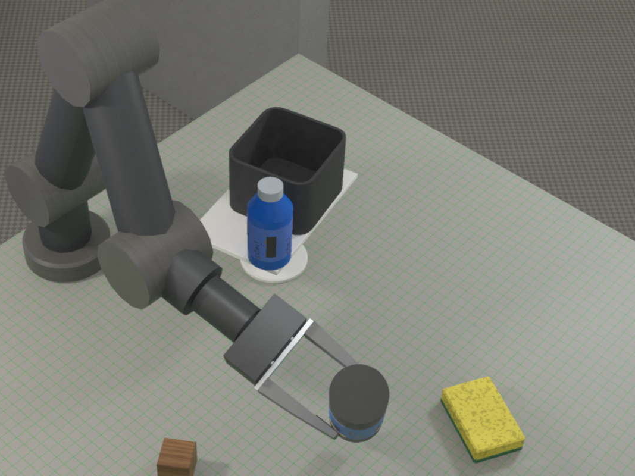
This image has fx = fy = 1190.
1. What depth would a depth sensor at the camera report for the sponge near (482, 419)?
The camera is 140.6 cm from the sponge near (482, 419).
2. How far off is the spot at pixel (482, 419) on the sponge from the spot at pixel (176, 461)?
About 36.3 cm, straight-line.
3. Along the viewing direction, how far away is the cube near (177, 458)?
Estimated at 133.4 cm.
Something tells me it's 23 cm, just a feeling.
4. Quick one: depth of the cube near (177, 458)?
133.4 cm, roughly.
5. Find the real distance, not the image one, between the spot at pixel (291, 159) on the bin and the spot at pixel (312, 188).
~14.6 cm
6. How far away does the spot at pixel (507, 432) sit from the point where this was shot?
139.5 cm or so.
